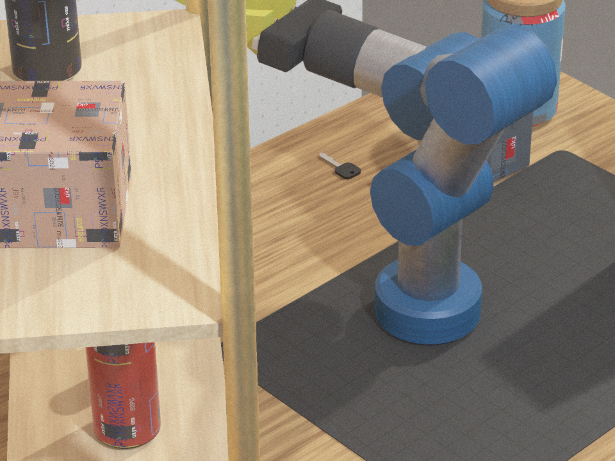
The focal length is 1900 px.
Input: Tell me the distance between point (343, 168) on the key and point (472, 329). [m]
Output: 0.27
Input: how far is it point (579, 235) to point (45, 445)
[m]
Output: 0.54
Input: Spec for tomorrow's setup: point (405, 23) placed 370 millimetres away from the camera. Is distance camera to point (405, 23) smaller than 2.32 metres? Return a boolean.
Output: False
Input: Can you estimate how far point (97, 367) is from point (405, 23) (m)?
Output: 2.53
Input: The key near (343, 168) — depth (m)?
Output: 1.82
